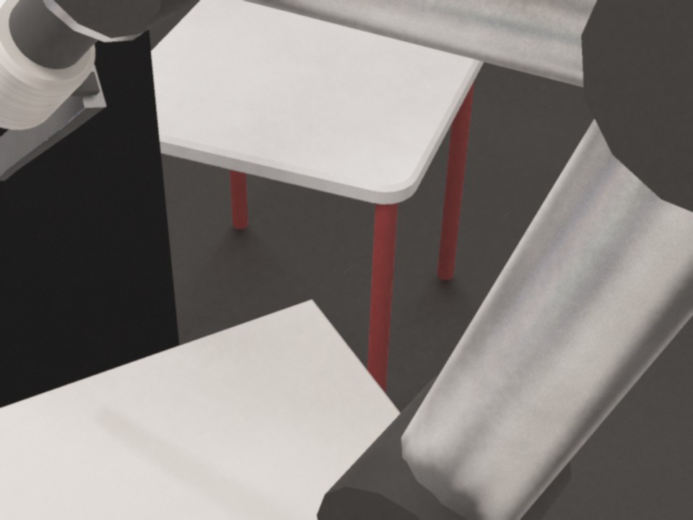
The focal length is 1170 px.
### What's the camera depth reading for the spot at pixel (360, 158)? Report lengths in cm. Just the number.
146.2

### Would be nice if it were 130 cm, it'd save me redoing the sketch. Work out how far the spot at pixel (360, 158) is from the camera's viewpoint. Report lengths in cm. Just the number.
146.2

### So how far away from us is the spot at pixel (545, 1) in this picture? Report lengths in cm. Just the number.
37.7

